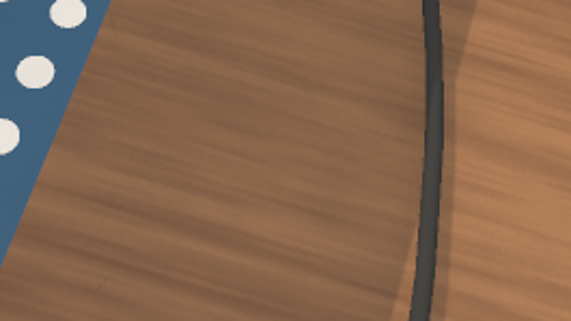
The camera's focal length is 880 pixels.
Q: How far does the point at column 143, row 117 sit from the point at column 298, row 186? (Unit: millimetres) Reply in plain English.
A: Straight-line distance, the point at column 298, row 186 to the point at column 143, row 117: 46 mm.
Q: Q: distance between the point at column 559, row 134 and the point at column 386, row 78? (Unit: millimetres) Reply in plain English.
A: The direct distance between the point at column 559, row 134 and the point at column 386, row 78 works out to 53 mm.
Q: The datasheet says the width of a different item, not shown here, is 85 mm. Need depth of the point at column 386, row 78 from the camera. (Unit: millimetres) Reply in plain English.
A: In camera coordinates, the point at column 386, row 78 has a depth of 257 mm.
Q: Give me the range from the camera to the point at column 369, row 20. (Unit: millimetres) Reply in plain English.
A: Seen from the camera, the point at column 369, row 20 lies at a depth of 264 mm.
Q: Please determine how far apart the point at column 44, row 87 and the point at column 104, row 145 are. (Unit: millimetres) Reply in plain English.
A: Straight-line distance, the point at column 44, row 87 to the point at column 104, row 145: 24 mm.
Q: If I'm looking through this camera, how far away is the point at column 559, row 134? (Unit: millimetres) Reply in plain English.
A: The range from the camera to the point at column 559, row 134 is 259 mm.
